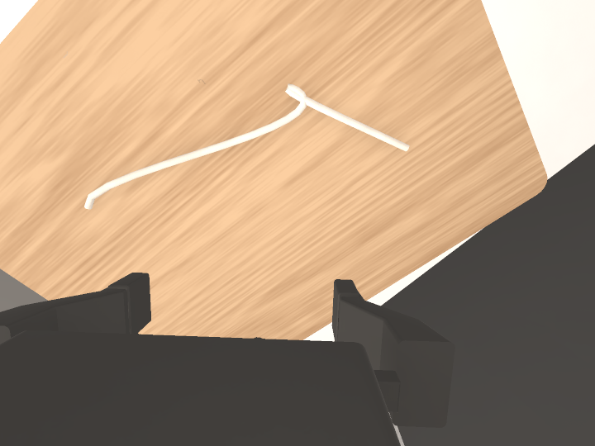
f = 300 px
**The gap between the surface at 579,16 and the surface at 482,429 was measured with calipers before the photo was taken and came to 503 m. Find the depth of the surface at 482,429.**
438 millimetres

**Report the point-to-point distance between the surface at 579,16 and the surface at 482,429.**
503 m can't be right. It looks like about 503 millimetres.

